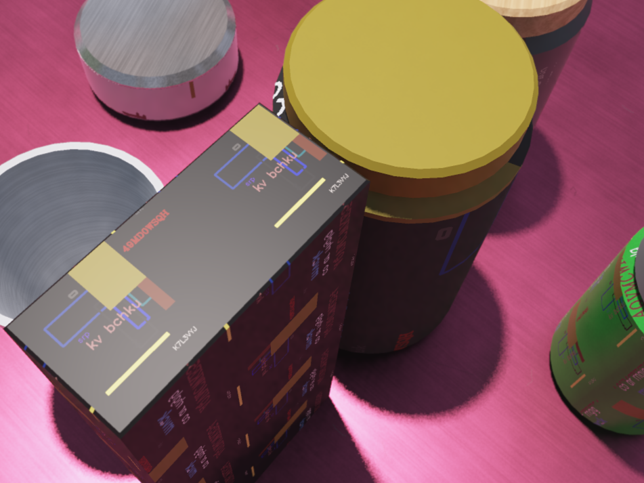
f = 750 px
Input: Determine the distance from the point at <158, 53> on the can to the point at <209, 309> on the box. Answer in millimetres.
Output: 255 mm
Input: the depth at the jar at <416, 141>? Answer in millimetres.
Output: 224 mm
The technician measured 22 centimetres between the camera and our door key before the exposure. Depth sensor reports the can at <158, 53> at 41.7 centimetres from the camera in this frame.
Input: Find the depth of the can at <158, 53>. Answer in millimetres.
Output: 417 mm
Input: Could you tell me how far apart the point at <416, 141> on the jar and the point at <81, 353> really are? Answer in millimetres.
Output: 126 mm
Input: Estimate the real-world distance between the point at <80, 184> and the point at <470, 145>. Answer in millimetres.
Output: 163 mm
